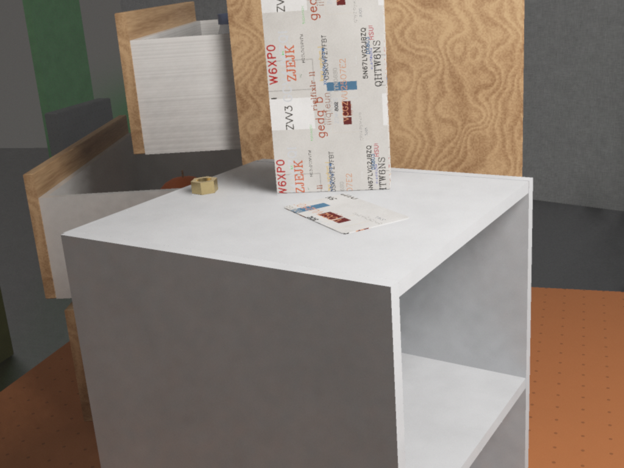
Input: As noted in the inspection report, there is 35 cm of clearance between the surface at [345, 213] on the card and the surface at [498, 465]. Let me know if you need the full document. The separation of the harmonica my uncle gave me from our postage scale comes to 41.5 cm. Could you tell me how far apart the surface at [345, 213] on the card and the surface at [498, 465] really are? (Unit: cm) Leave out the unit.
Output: 35
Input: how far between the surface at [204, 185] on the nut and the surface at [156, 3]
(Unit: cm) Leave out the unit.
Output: 640.8
